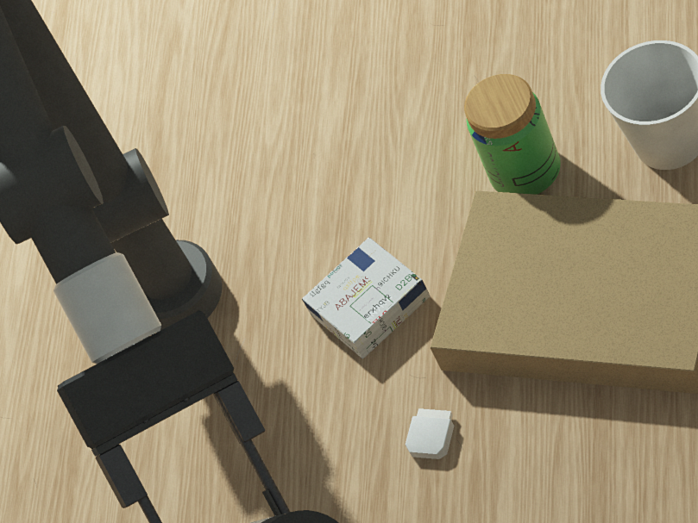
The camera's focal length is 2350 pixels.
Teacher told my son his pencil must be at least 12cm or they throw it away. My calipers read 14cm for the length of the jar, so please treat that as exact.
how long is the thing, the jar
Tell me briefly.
The longest visible dimension of the jar is 14cm.
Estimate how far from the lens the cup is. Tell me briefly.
In camera coordinates, the cup has a depth of 257cm.
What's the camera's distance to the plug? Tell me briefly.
The plug is at a depth of 245cm.
